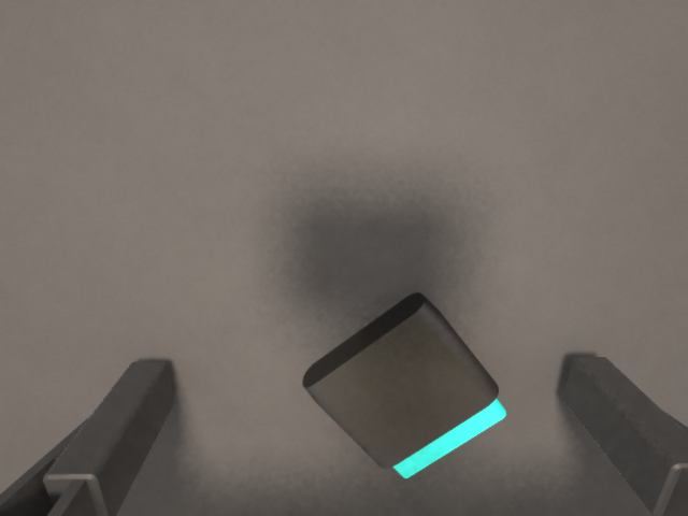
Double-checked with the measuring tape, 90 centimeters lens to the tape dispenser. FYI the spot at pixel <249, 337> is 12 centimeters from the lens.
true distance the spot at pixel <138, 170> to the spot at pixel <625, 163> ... 13 centimeters
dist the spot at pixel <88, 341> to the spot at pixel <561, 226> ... 14 centimeters
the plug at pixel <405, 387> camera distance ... 11 centimeters
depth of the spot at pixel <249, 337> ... 12 centimeters
